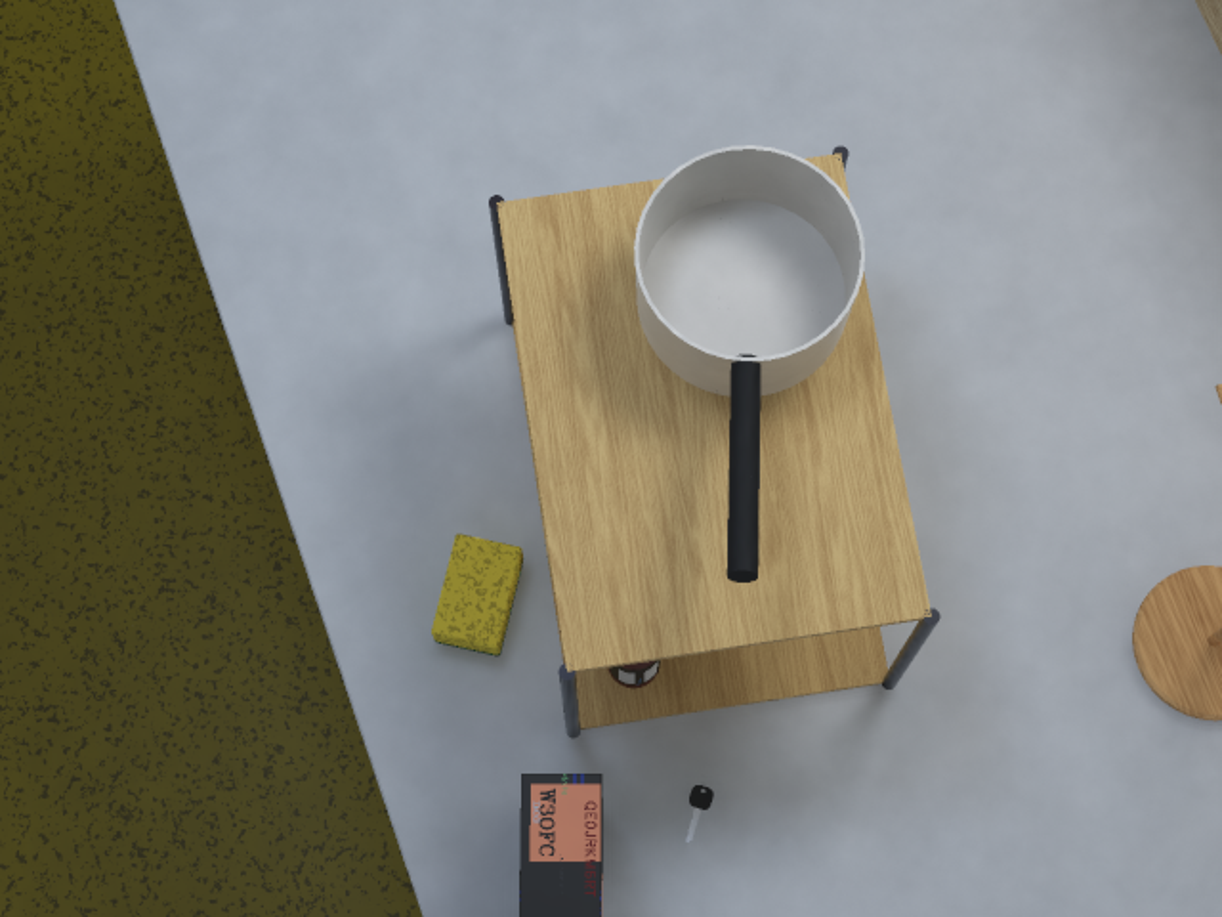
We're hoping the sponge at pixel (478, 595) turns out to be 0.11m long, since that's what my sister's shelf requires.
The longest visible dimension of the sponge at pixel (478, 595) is 0.1m.
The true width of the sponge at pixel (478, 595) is 0.06m.
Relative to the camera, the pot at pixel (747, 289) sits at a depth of 1.76m.
